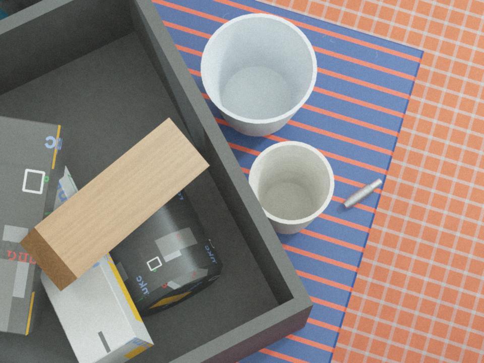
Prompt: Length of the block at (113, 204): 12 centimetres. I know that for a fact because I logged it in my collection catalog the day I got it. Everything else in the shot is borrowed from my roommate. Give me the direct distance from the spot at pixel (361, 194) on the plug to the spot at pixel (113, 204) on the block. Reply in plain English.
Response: 20.7 centimetres

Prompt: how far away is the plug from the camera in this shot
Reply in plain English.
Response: 90.4 centimetres.

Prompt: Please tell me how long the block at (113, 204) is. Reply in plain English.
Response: 12 centimetres, going by the figure you gave.

